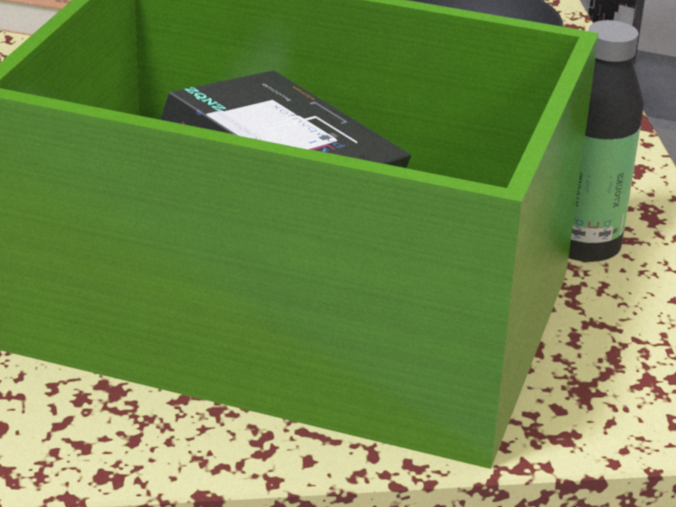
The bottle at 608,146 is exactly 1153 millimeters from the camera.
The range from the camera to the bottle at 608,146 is 1153 millimeters.
